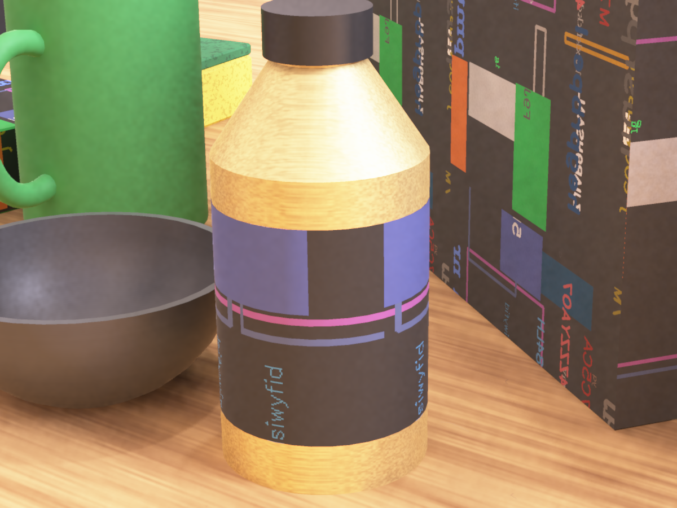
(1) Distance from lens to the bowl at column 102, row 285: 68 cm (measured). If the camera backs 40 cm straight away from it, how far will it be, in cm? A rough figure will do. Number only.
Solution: 108
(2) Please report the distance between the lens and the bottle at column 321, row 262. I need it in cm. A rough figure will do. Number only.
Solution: 51
